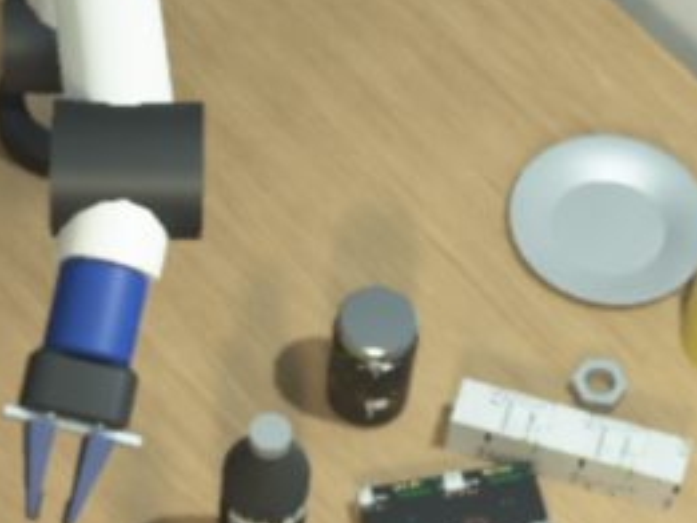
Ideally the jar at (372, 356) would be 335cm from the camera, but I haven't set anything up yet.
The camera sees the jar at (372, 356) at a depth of 230cm.
